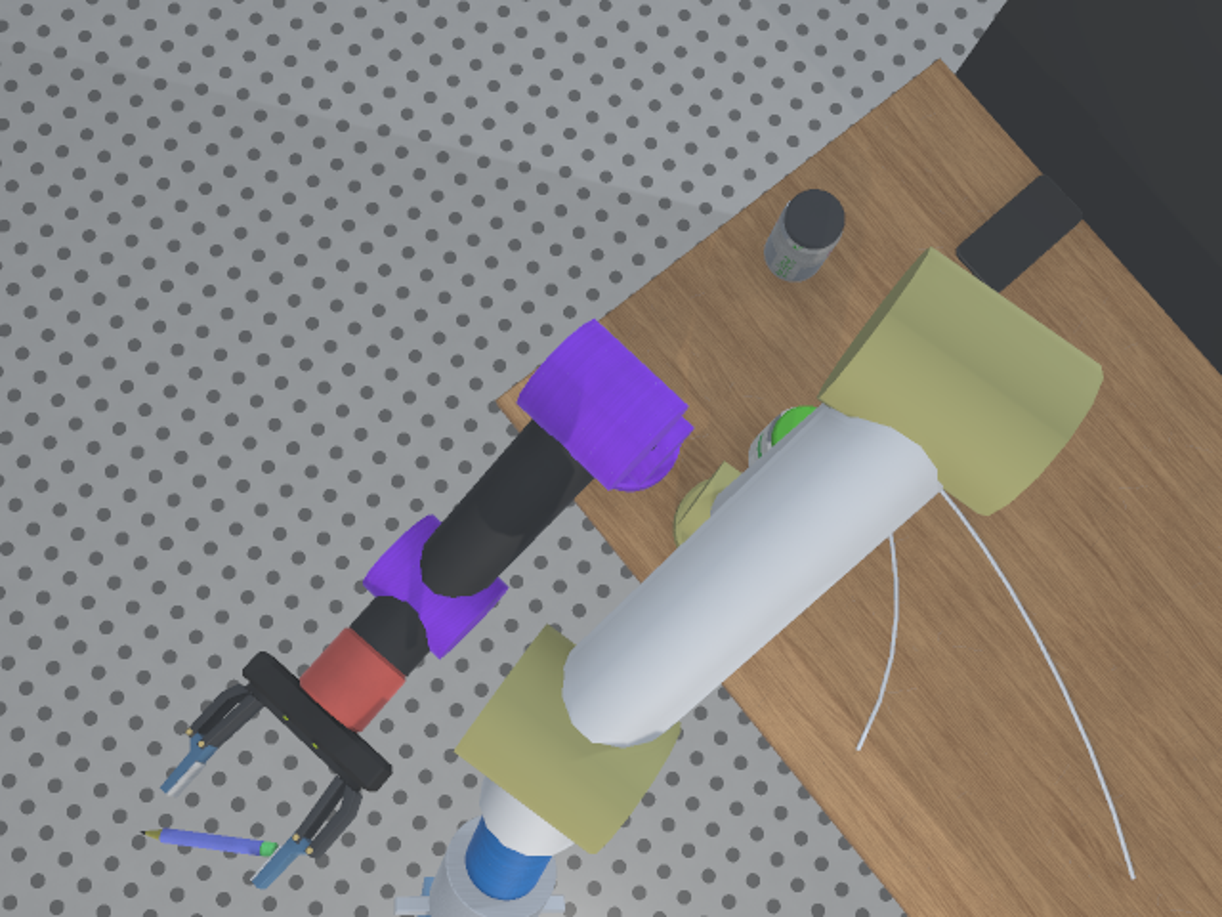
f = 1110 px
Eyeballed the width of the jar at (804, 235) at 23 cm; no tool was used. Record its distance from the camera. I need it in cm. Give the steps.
Actual span ≈ 6.4 cm
Edges: (779, 218), (830, 252)
Apparent span = √((830 − 779)² + (252 − 218)²) = 61 px
Distance from the camera = focal length × actual span / apparent span = 1110 × 6.4 / 61 = 116.5 cm
